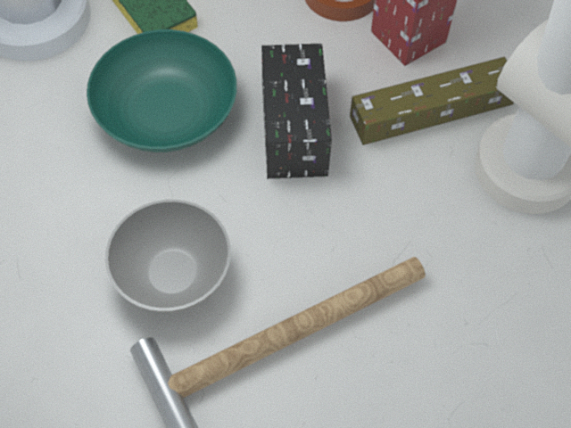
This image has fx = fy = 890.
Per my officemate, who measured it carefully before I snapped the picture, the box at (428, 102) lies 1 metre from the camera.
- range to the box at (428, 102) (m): 1
